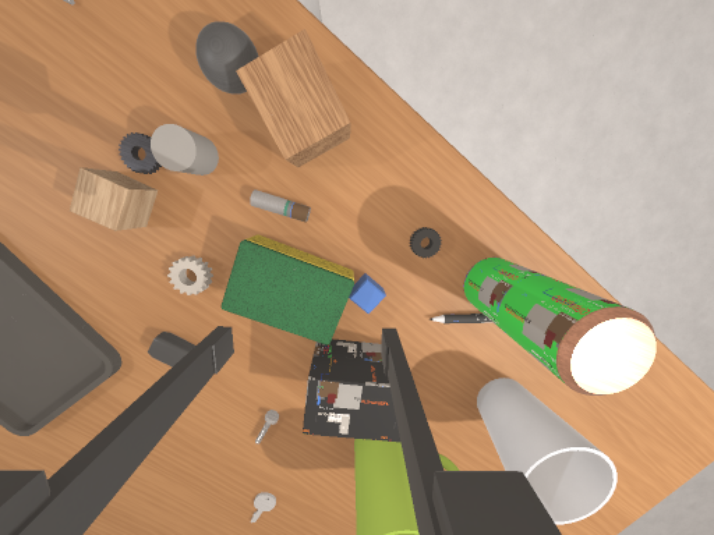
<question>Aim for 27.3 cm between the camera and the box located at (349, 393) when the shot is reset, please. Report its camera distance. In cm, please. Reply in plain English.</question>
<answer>The box located at (349, 393) sits about 22.3 cm away.</answer>
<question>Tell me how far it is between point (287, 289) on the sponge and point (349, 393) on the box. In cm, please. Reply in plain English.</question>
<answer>Around 9.8 cm, point to point.</answer>
